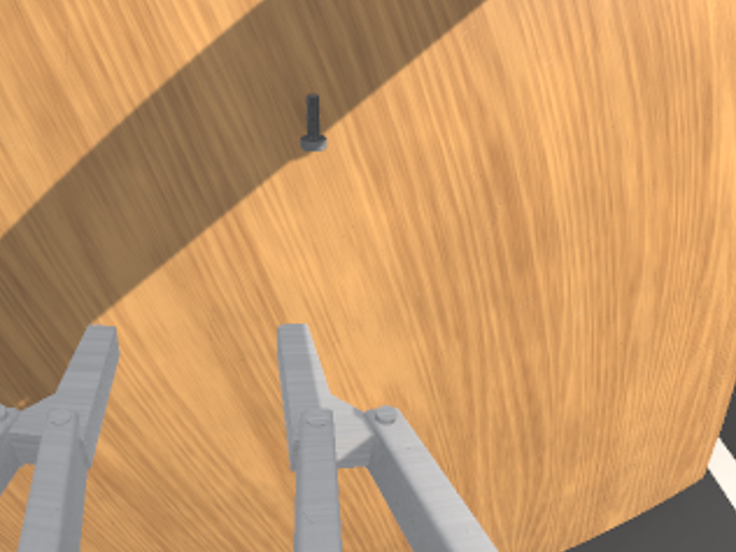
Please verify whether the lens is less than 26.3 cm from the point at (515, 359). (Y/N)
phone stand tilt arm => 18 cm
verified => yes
N
